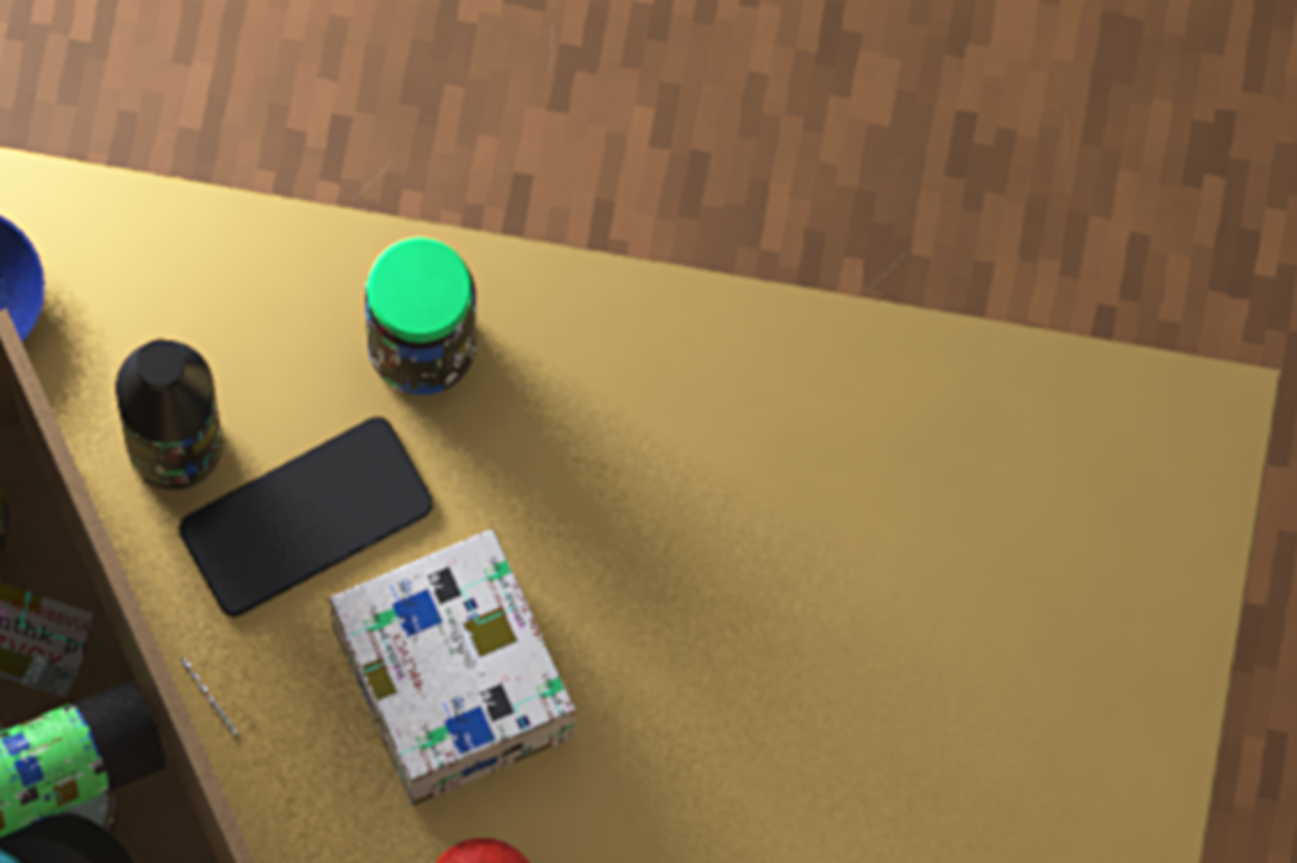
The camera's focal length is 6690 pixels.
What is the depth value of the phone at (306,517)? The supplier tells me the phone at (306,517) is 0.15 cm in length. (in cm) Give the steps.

0.15 cm can't be right, so I'll go by the picture.
Physical span ≈ 15.4 cm
Opposite edges: (201, 571), (410, 460)
Apparent span = √((410 - 201)² + (571 - 460)²) = 237 px
Depth = focal length · physical span / apparent span = 6690 · 15.4 / 237 = 434.7 cm
